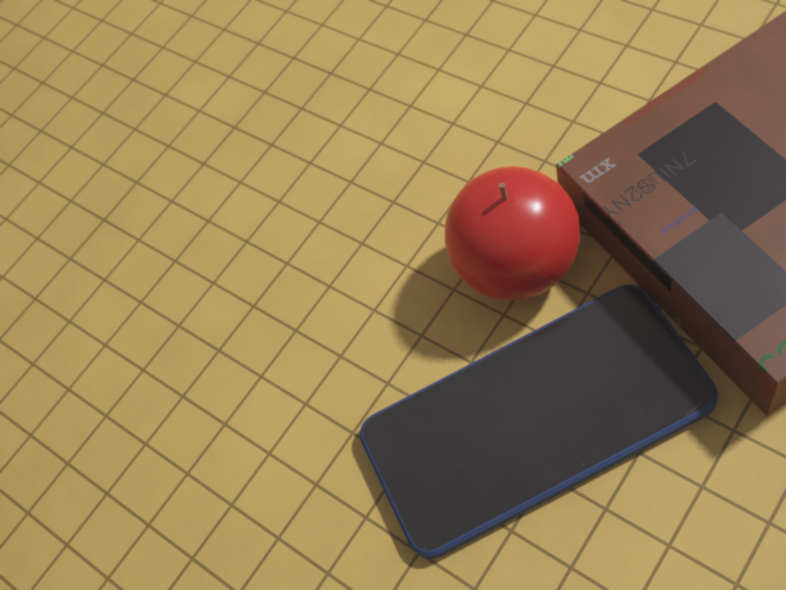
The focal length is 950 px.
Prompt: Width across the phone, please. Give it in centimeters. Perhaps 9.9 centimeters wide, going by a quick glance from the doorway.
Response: 7.1 centimeters

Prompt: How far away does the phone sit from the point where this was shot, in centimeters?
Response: 41.2 centimeters

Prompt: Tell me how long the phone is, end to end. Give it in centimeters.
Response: 14.6 centimeters

